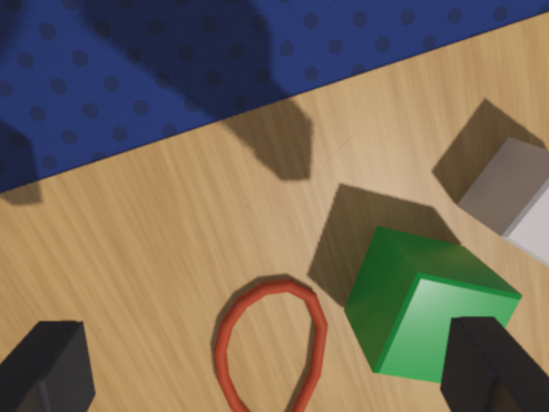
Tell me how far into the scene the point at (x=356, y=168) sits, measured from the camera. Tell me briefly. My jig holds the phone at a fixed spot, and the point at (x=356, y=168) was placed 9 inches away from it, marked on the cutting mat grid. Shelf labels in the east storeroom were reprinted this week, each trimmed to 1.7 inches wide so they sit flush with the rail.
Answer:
In camera coordinates, the point at (x=356, y=168) has a depth of 9 inches.
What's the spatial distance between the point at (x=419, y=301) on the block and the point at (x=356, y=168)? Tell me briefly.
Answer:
The point at (x=419, y=301) on the block and the point at (x=356, y=168) are 2.9 inches apart.
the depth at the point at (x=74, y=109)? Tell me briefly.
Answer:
The camera sees the point at (x=74, y=109) at a depth of 8 inches.
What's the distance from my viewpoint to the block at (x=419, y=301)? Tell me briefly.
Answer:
The block at (x=419, y=301) has a depth from the camera of 7.7 inches.
